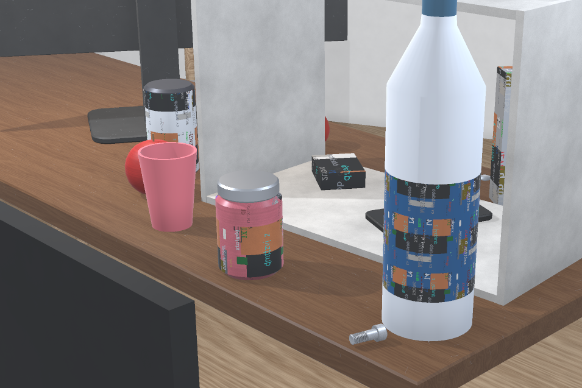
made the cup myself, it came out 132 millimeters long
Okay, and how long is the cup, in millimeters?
132 millimeters
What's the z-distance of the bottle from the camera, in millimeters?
roughly 1097 millimeters
